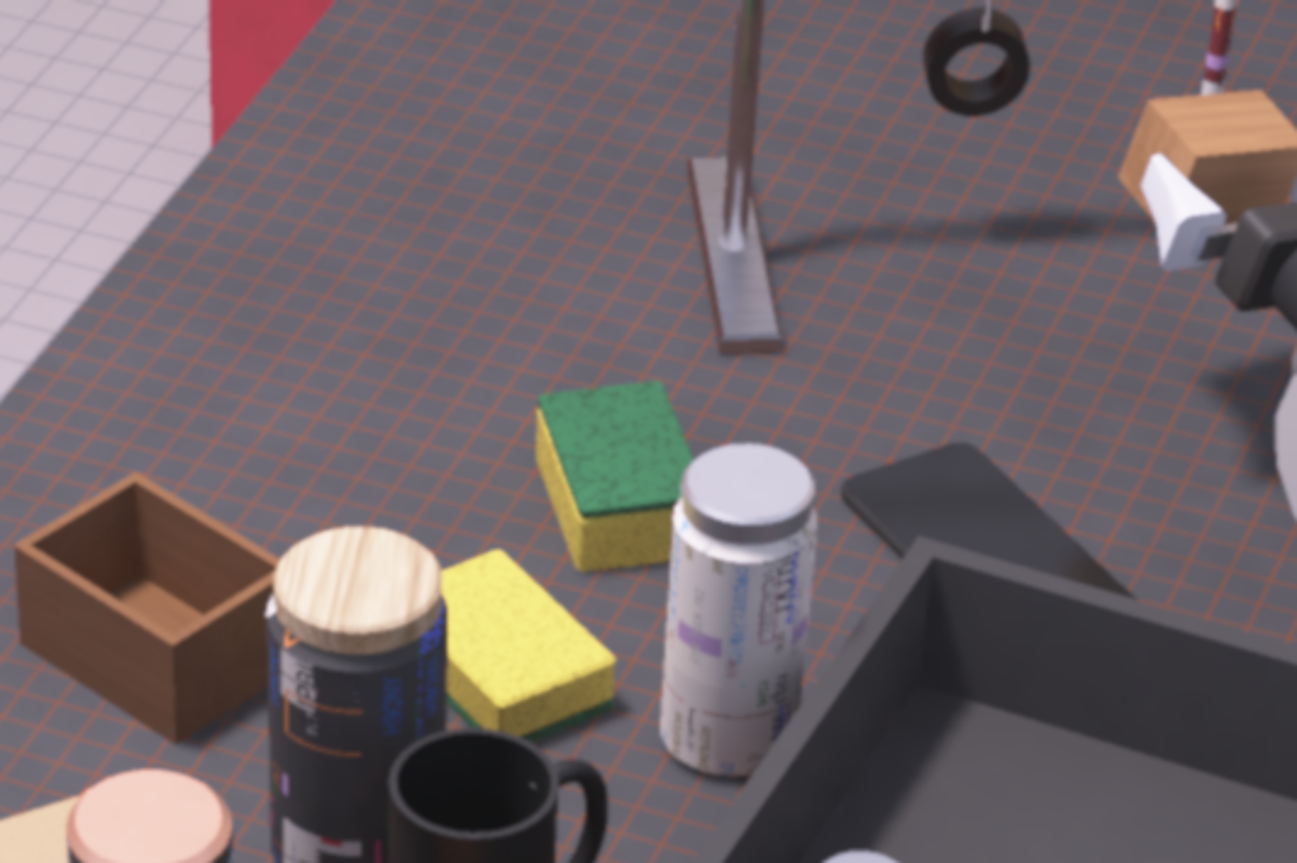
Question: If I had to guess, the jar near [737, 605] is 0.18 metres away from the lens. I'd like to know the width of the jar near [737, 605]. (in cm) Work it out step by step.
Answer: Distance: about 190.4 cm
Endpoints: (668, 605), (807, 614)
Span in the image = sqrt((807 - 668)^2 + (614 - 605)^2) = 139 px
Focal length: about 4480 px
Physical span = distance * span in the image / focal length = 190.4 * 139 / 4480 = 5.9 cm
